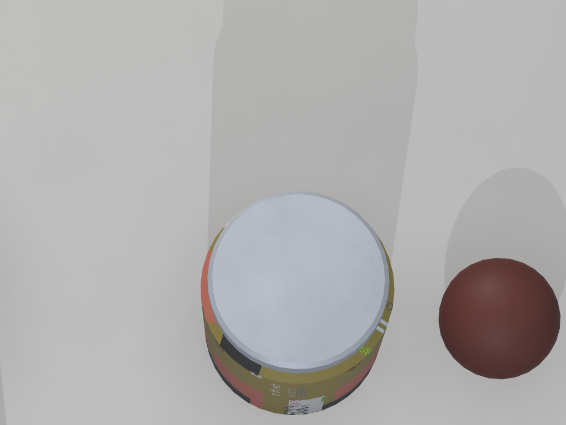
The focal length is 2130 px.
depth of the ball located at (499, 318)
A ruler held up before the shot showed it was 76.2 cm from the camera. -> 76.2 cm.
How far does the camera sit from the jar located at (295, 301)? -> 71.1 cm.
